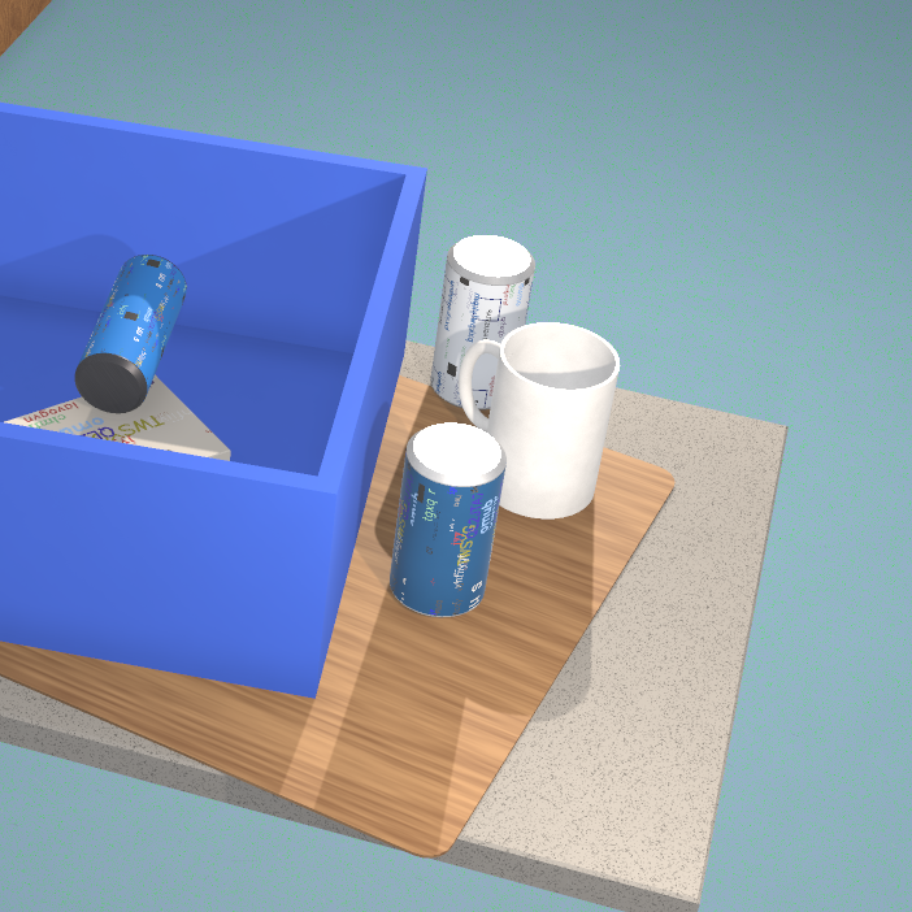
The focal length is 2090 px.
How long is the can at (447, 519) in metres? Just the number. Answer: 0.13
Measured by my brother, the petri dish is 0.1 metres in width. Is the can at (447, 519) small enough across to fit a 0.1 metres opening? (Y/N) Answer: Y.
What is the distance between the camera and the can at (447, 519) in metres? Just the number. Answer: 1.36
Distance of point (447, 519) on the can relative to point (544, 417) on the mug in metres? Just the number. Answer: 0.14
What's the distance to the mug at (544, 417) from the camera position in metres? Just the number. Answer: 1.46
